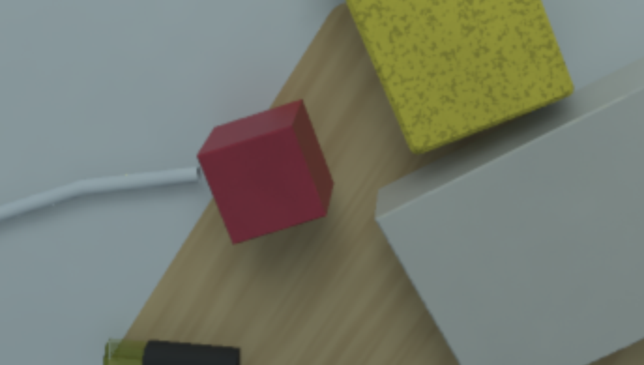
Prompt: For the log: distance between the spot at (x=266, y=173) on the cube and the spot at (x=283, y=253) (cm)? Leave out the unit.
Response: 5.6

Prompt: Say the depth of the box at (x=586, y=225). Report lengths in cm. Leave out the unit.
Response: 37.4

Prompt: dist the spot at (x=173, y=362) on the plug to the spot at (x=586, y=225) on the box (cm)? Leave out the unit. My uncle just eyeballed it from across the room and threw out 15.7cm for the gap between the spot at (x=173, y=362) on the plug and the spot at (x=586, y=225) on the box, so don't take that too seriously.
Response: 16.5

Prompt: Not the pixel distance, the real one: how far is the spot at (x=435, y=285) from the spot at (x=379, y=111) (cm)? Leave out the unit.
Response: 6.6

